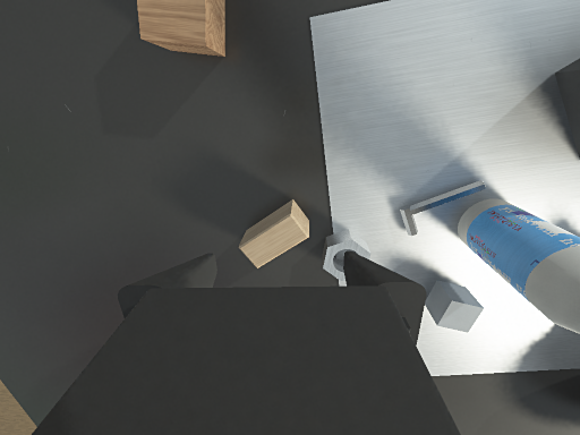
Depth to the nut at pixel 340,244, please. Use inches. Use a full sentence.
The nut at pixel 340,244 is at a depth of 9.2 in.
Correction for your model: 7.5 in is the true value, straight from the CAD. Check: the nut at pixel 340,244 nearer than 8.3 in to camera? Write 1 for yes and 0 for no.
1
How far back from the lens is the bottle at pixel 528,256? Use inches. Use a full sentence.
Seen from the camera, the bottle at pixel 528,256 lies at a depth of 5.4 in.
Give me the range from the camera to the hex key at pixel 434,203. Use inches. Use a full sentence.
The hex key at pixel 434,203 is at a depth of 7.3 in.
